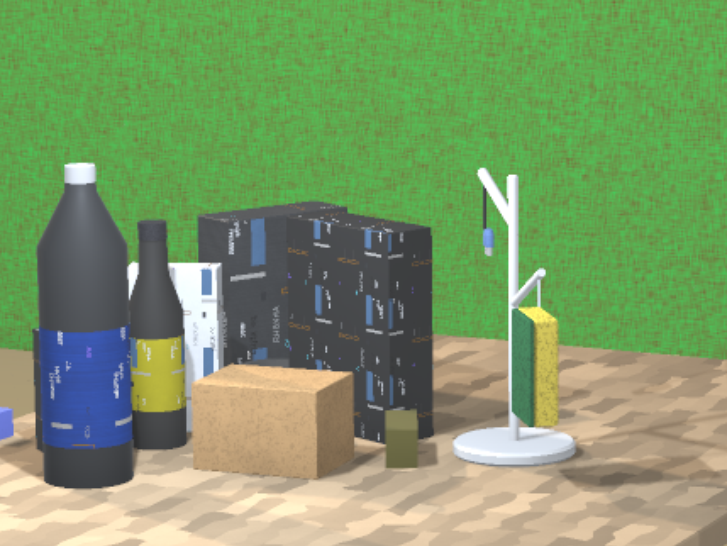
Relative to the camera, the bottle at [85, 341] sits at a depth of 3.17 metres.
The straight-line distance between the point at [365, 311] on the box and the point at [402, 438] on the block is 0.17 metres.
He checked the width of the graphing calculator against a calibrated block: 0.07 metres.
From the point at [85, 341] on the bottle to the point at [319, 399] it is 0.24 metres.
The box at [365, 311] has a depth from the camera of 3.36 metres.
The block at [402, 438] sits 3.26 metres from the camera.
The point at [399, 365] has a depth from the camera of 3.35 metres.
